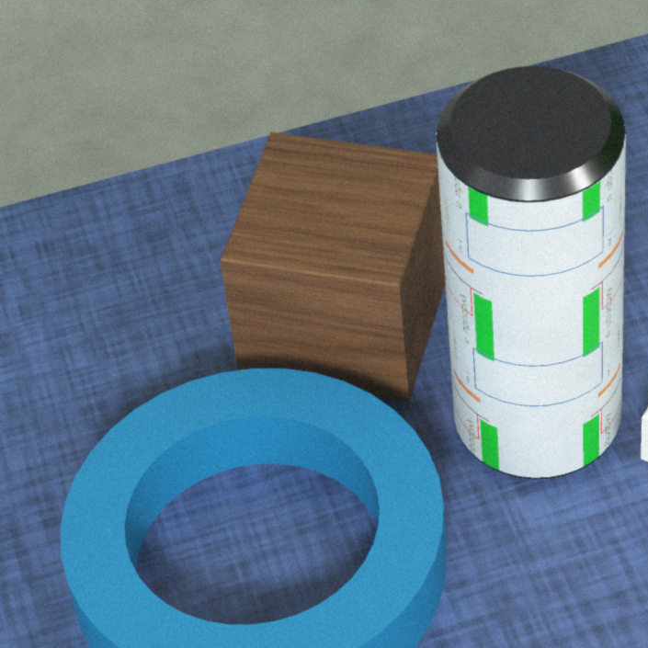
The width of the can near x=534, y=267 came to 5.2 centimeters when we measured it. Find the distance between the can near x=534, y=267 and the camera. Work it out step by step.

Actual size ≈ 5.2 cm, as given
Endpoints: (445, 272), (623, 272)
Size in the image = 623 − 445 = 178 px
Focal length ≈ 2430 px
Depth = focal length × actual size ÷ size in the image = 2430 × 5.2 ÷ 178 = 71.0 cm
